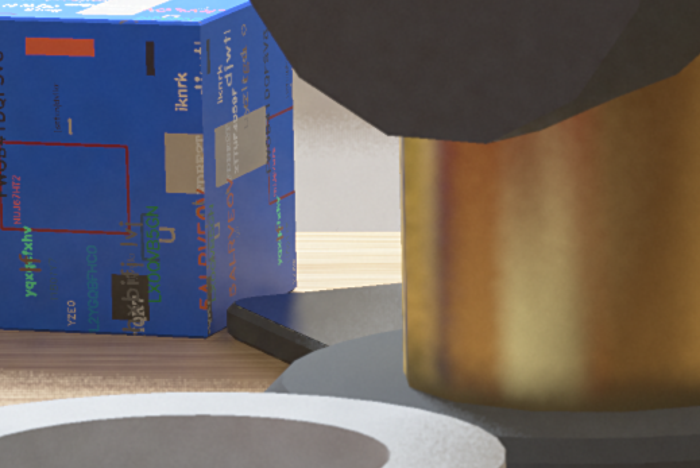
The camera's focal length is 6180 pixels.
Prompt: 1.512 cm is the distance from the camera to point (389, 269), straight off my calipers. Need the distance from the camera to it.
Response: That 1.512 cm doesn't fit this picture. I'd estimate 1.512 meters.

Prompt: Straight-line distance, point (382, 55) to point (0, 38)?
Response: approximately 0.29 meters

